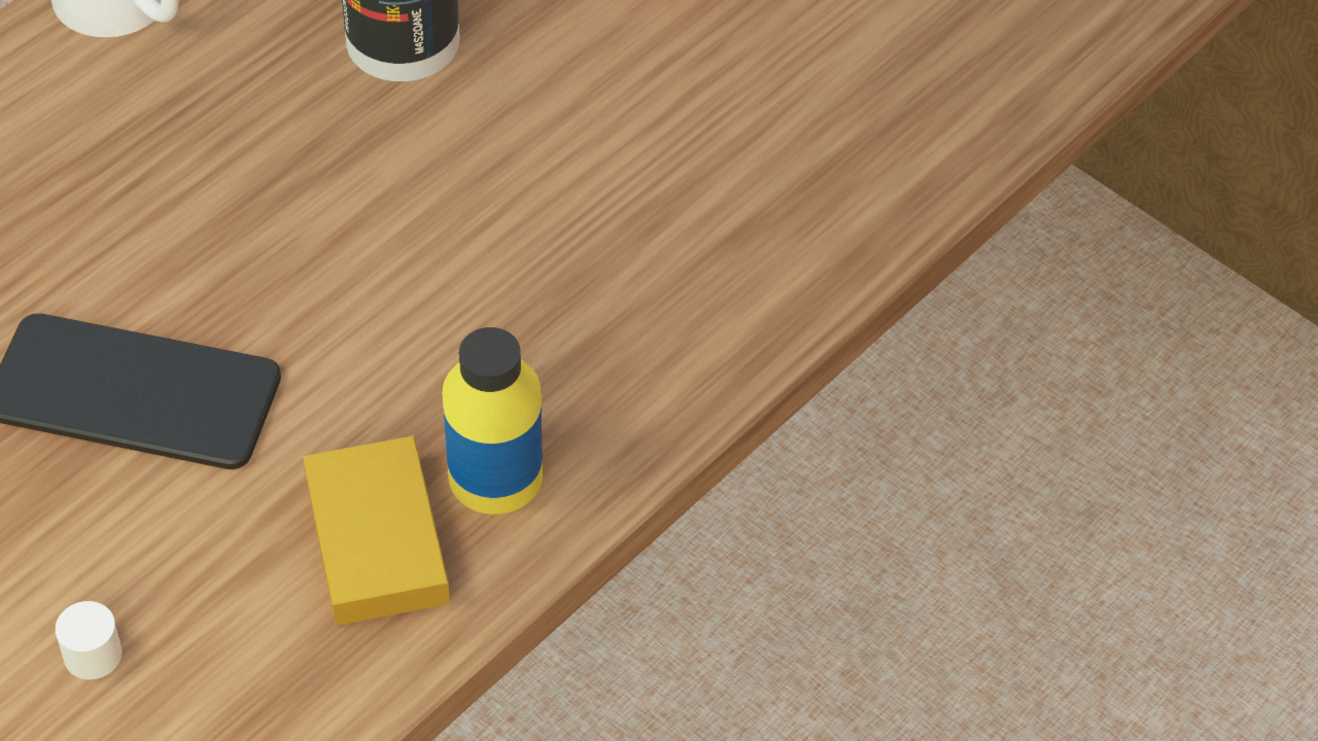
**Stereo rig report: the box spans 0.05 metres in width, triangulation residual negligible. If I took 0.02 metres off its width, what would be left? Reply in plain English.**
It works out to 0.03 metres.

